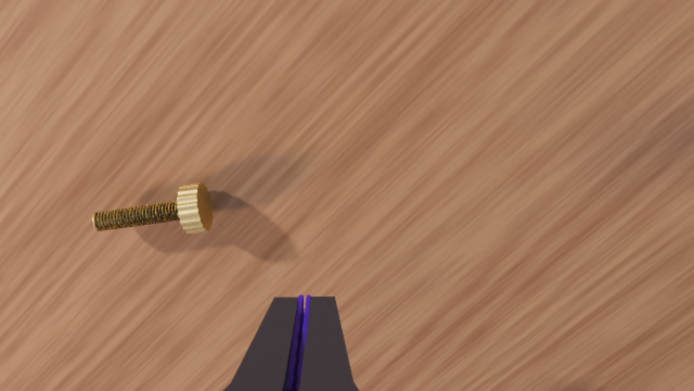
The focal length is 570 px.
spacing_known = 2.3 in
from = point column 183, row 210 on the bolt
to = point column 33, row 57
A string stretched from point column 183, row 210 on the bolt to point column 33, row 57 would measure 2.3 in.
